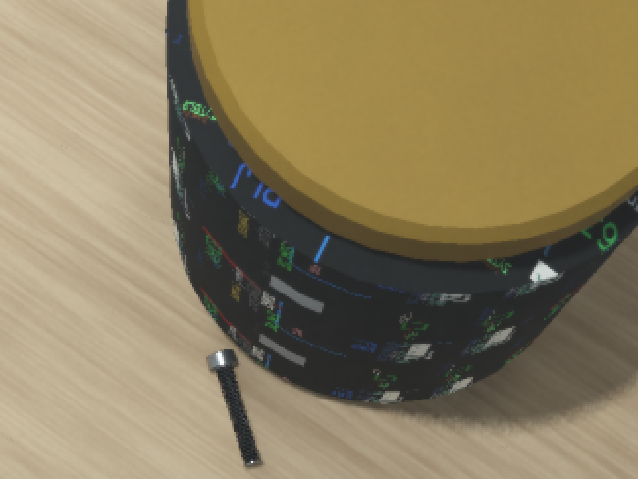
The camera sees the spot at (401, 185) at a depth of 0.289 m.
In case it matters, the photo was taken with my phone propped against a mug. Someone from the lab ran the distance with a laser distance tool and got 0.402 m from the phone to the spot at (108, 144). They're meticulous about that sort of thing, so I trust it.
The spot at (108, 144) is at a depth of 0.402 m.
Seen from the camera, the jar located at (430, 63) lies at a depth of 0.278 m.
